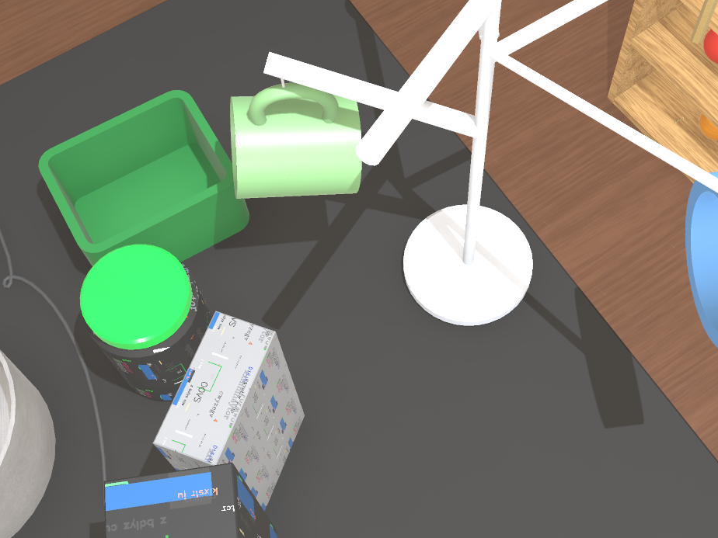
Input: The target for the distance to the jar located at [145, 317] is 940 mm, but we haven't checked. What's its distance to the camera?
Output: 724 mm
